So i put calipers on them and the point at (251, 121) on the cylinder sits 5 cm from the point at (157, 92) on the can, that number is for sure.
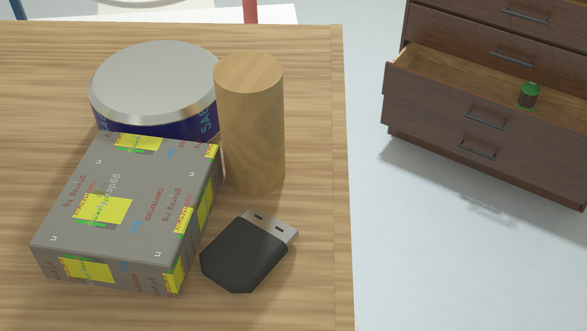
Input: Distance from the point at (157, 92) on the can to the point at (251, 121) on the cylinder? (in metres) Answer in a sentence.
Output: It comes to 0.05 m.
